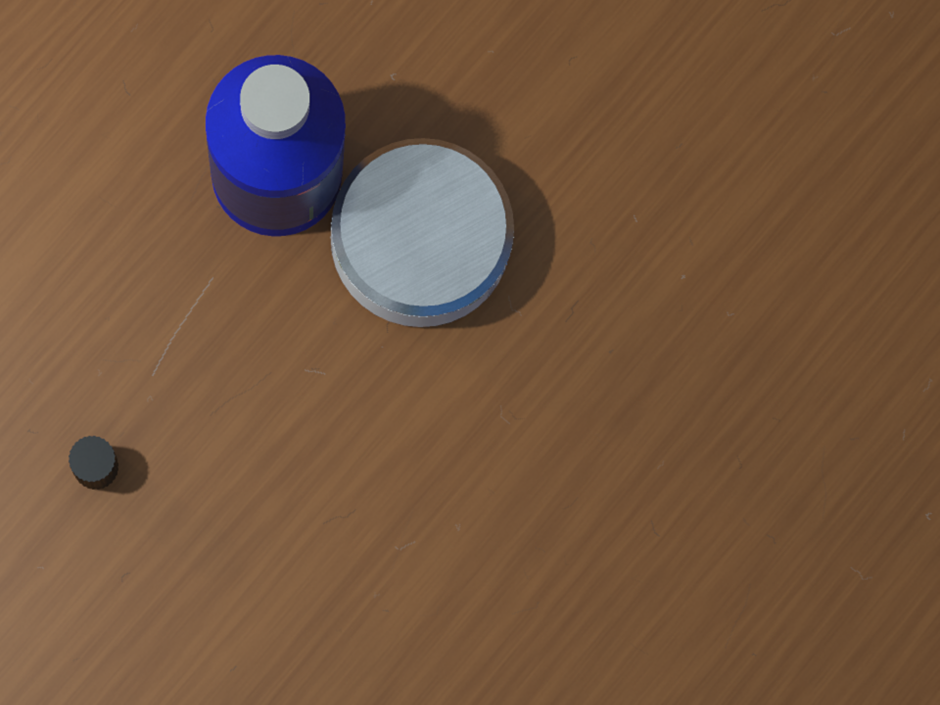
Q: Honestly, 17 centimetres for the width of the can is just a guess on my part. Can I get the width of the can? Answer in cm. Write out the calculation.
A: Depth ≈ 132.1 cm
Edge pixels: (331, 232), (513, 232)
Size in pixels = 513 - 331 = 182 px
Focal length ≈ 2850 px
Physical size = depth × size in pixels / focal length = 132.1 × 182 / 2850 = 8.4 cm
